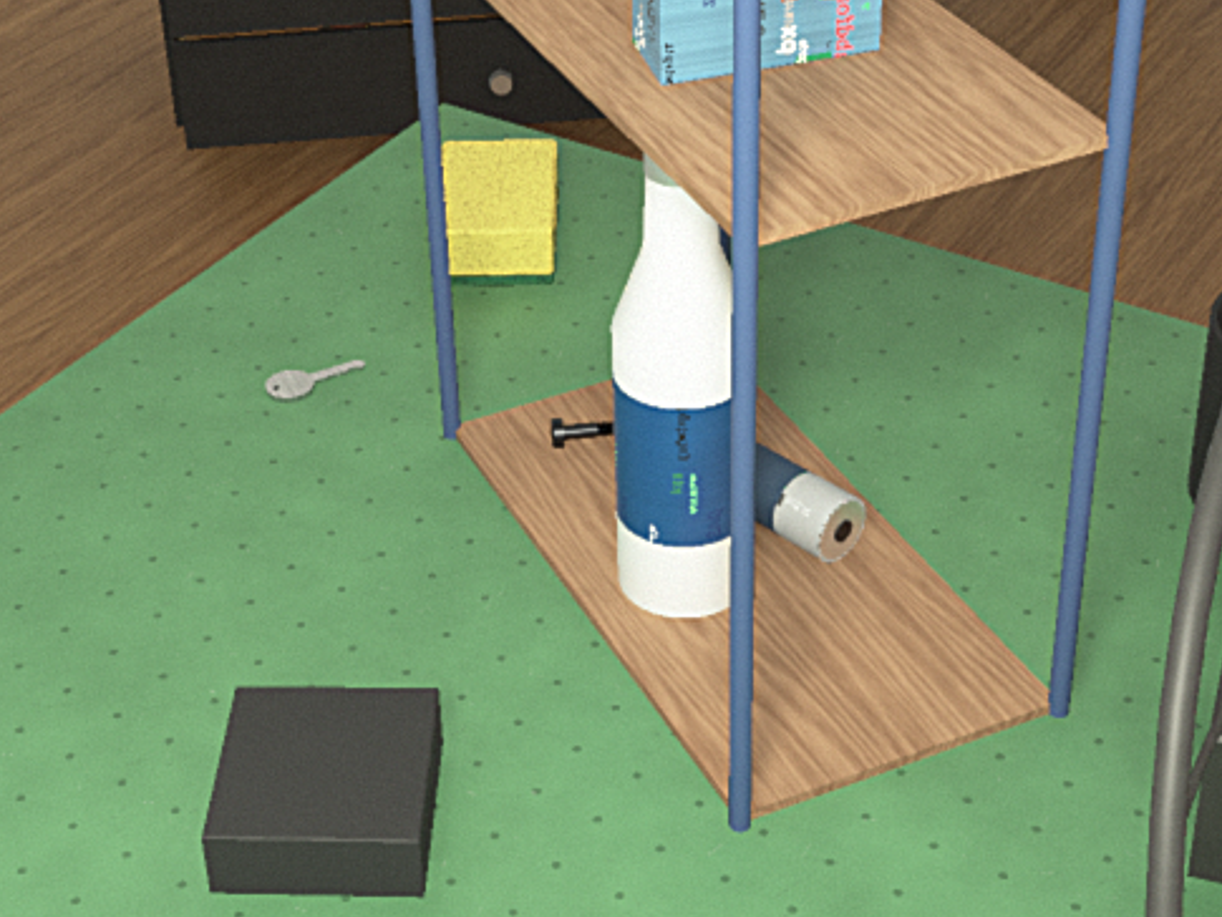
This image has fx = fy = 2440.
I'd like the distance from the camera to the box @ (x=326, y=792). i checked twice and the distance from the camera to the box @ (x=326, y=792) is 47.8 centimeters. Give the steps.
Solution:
Distance from the camera: about 47.8 cm (from the question)
Answer: 47.8 cm
